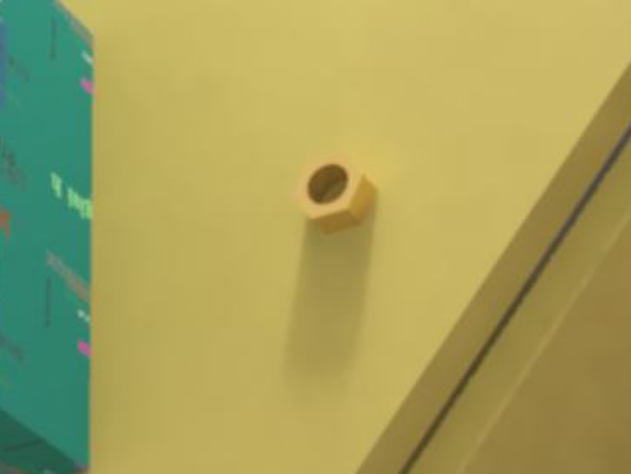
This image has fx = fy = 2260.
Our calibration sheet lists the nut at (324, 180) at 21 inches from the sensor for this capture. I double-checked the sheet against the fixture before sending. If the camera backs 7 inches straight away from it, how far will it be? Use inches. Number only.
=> 28
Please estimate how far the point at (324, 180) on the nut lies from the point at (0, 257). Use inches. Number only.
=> 3
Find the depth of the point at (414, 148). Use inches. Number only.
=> 20.9
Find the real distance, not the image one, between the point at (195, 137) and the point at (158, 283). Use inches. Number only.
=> 1.6
